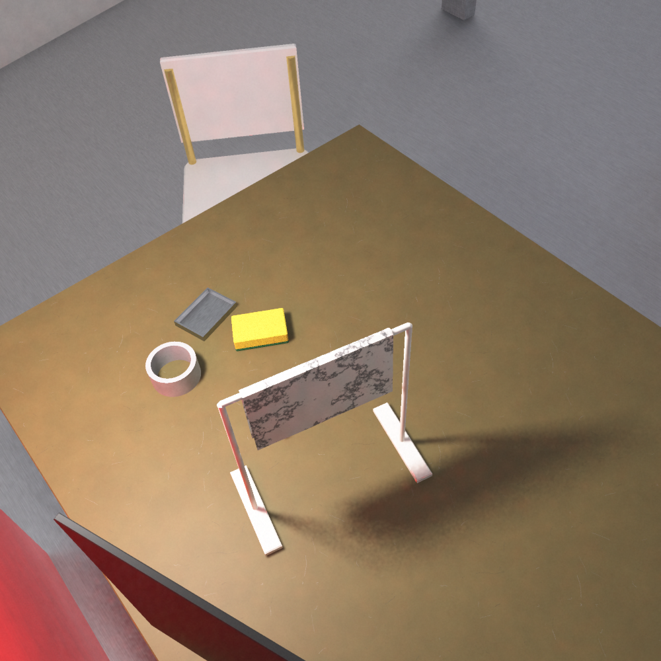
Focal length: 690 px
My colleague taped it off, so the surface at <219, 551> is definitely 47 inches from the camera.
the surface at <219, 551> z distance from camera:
47 inches
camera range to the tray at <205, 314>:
59.7 inches
